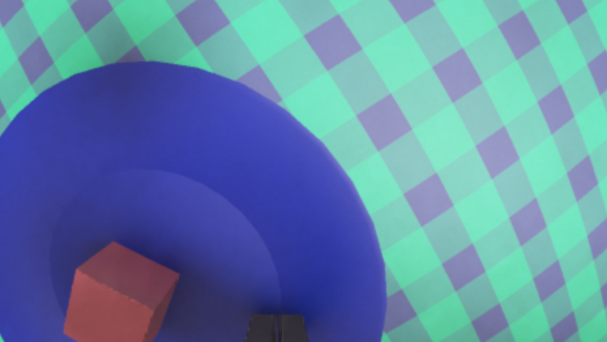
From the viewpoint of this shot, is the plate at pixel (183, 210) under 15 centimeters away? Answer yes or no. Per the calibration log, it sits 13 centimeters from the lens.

yes

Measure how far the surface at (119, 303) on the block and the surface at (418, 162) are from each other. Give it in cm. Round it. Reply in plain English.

Straight line: 11 centimeters.

